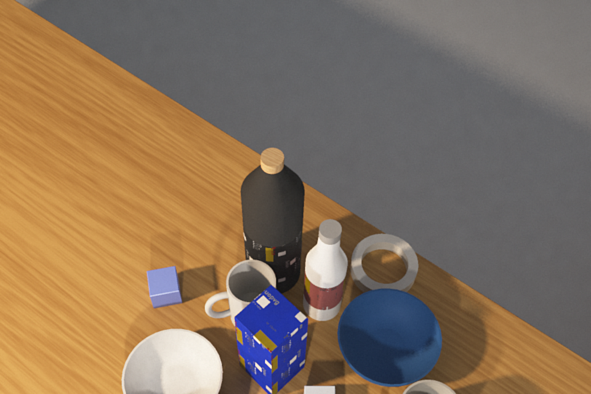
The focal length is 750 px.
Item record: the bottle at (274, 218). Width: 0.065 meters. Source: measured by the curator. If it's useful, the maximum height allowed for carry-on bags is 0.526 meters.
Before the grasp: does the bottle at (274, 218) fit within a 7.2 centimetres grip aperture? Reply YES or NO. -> YES.
